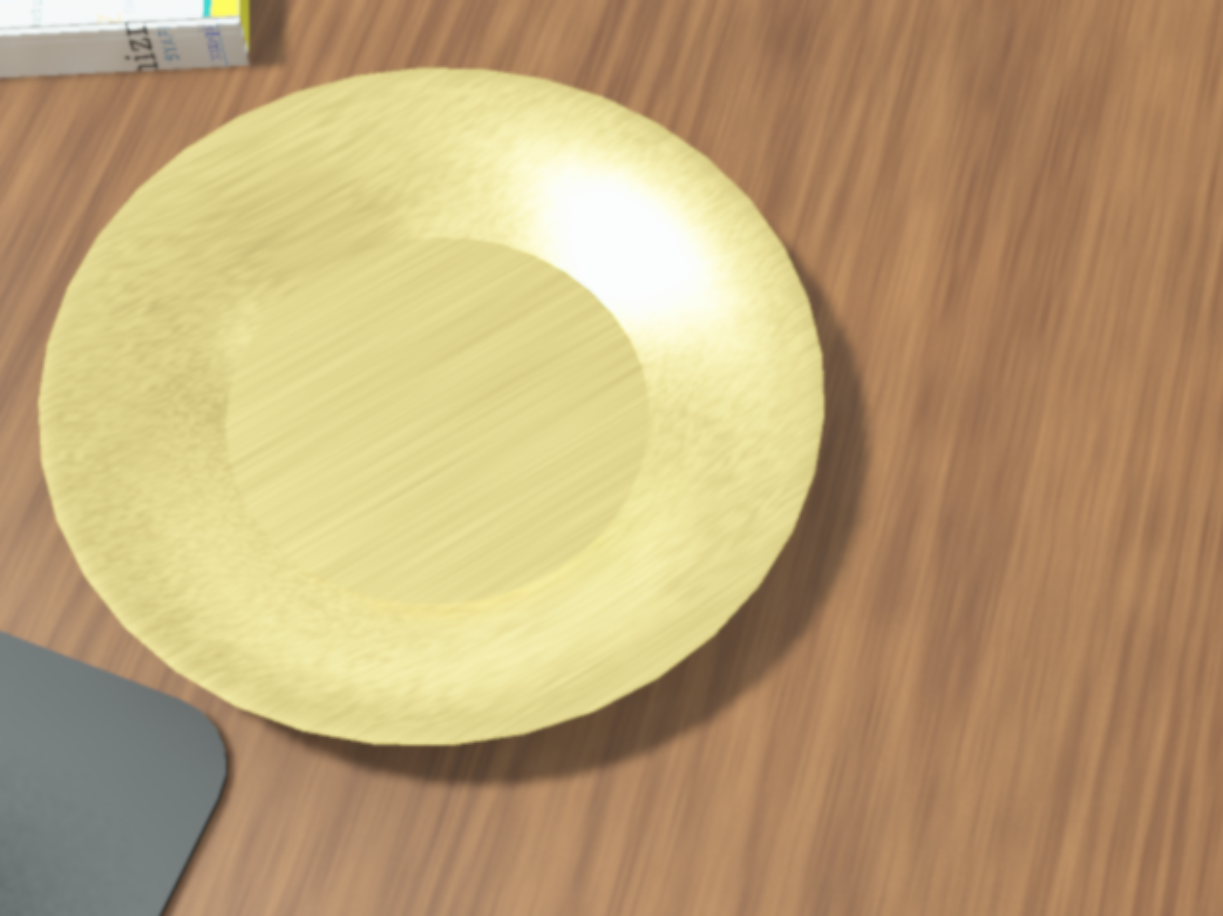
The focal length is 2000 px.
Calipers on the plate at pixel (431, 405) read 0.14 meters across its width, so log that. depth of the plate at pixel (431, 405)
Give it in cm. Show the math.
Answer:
Physical size ~ 14.0 cm, as given
Edge pixels: (39, 406), (822, 406)
Apparent size = 822 - 39 = 783 px
Distance = focal length * physical size / apparent size = 2000 * 14.0 / 783 = 35.8 cm
